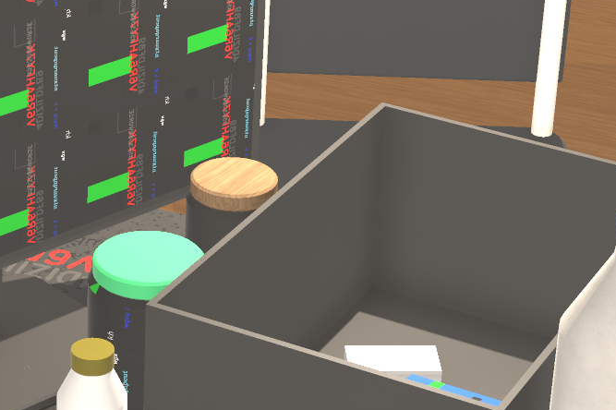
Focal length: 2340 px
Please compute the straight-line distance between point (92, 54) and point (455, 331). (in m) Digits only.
0.4
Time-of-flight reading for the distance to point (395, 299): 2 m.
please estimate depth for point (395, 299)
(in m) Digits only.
2
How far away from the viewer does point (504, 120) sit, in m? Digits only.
4.3
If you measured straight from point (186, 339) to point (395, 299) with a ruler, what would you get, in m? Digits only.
0.4
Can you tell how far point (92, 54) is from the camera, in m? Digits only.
1.8
